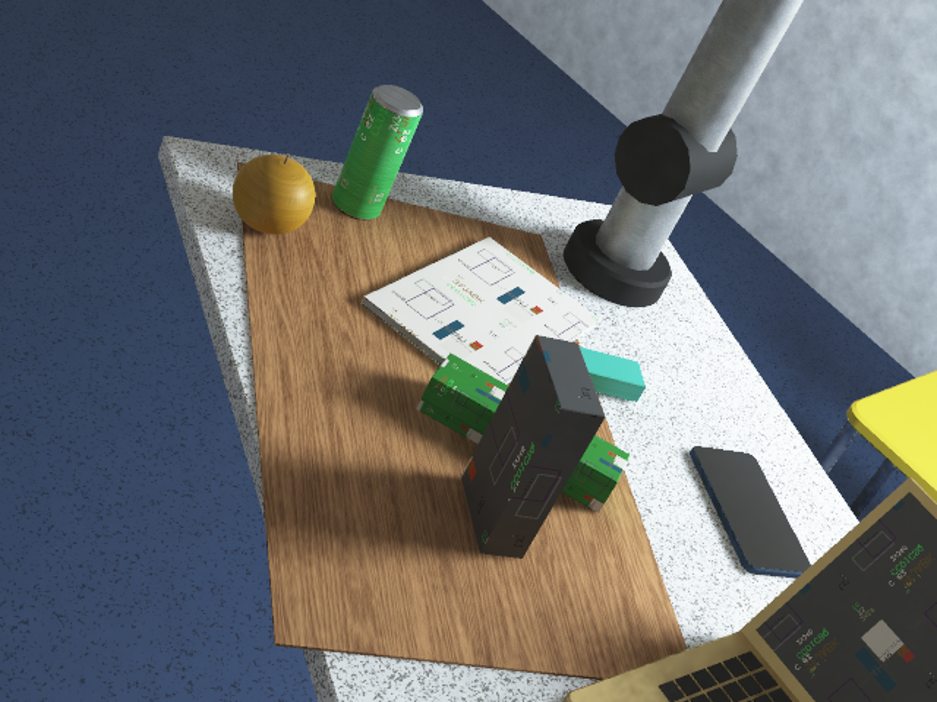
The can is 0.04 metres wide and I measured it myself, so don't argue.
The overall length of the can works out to 0.11 metres.
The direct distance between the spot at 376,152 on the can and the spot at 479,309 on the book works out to 0.15 metres.
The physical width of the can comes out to 0.04 metres.
